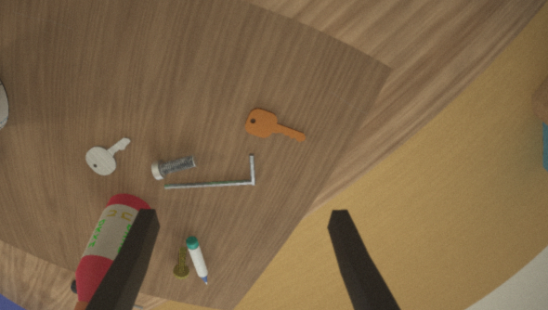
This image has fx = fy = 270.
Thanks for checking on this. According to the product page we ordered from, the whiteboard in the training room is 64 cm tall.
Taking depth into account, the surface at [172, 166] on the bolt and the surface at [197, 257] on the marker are 12 cm apart.
